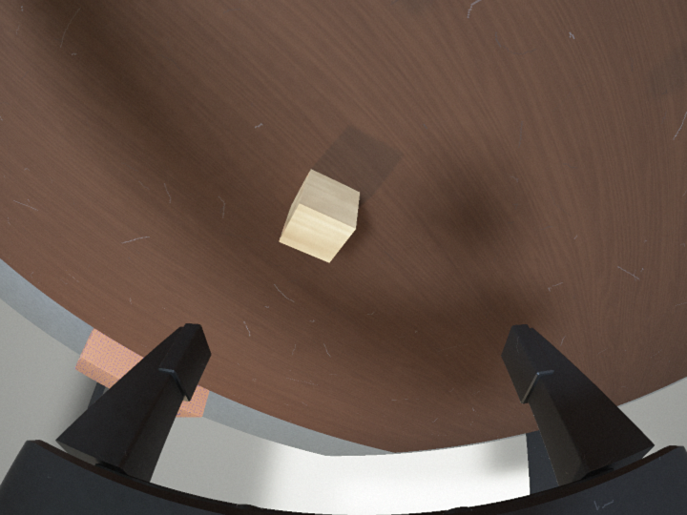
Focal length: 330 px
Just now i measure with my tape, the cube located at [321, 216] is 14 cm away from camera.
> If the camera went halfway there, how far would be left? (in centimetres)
7
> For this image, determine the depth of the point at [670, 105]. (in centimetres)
9
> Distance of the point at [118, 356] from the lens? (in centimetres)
113.2
